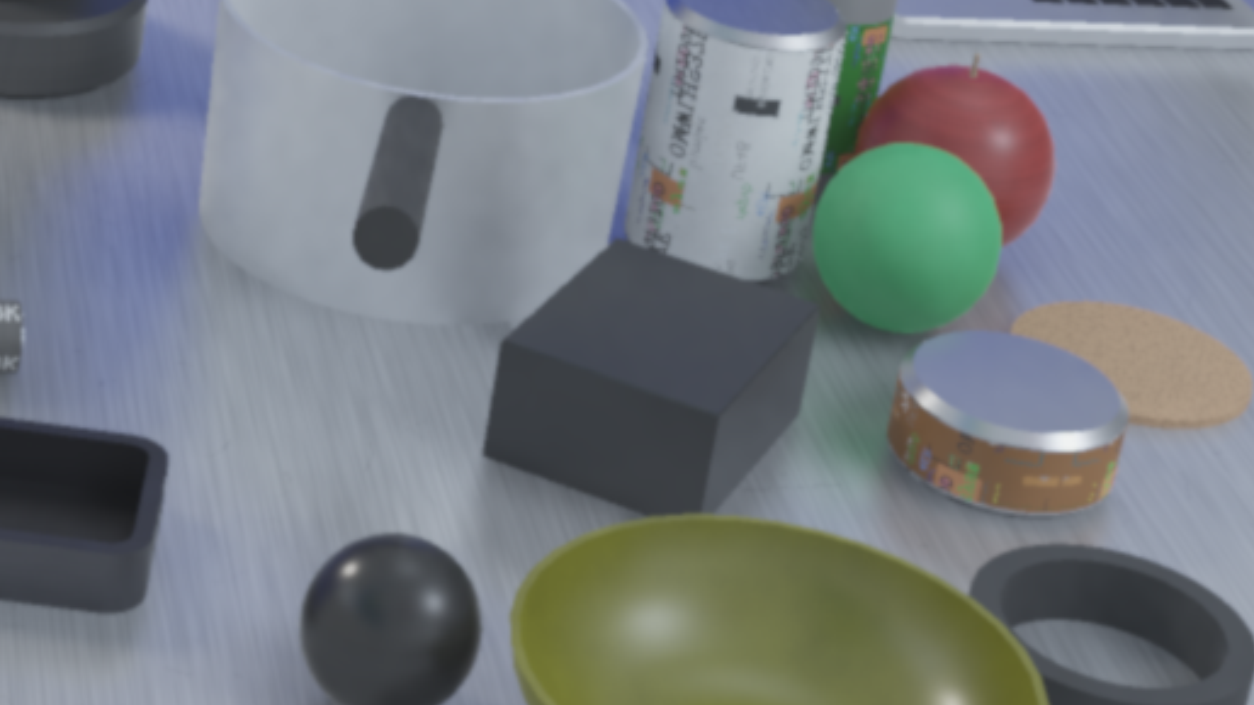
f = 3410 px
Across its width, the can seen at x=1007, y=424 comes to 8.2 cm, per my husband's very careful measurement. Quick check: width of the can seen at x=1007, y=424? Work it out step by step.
Actual size = 8.2 cm (given)
There's nothing to calculate: the width is 8.2 cm.
